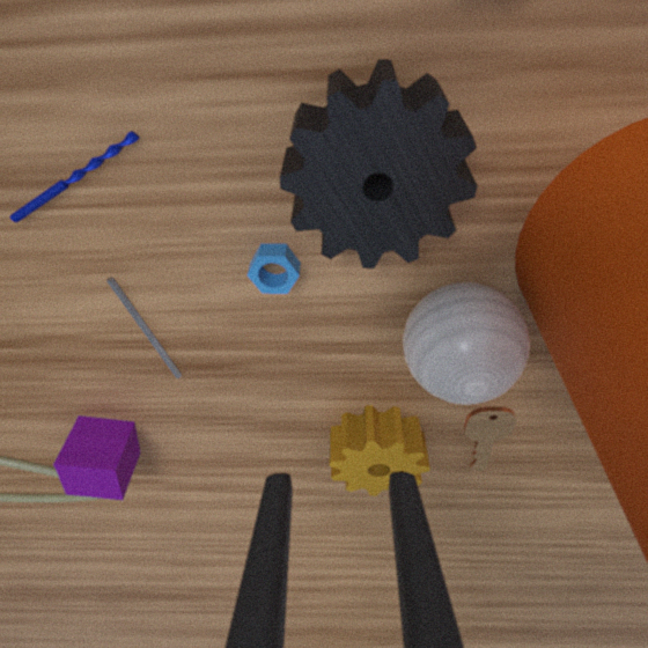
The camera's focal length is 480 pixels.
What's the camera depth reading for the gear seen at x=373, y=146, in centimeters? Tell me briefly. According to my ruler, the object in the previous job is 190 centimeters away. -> 12.4 centimeters, roughly.
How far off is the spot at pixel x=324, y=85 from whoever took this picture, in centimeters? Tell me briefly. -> I'd estimate 13.4 centimeters.
